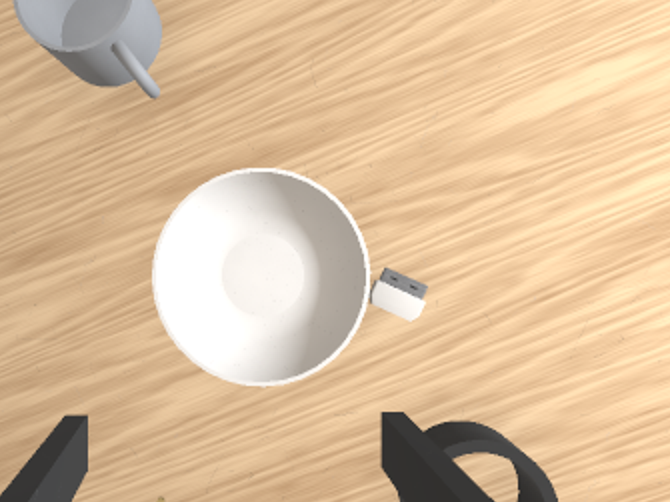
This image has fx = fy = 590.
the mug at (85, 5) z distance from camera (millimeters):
432
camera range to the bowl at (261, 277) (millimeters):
436
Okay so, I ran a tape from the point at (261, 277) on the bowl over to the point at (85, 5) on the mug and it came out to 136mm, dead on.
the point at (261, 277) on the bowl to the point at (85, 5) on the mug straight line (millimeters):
136
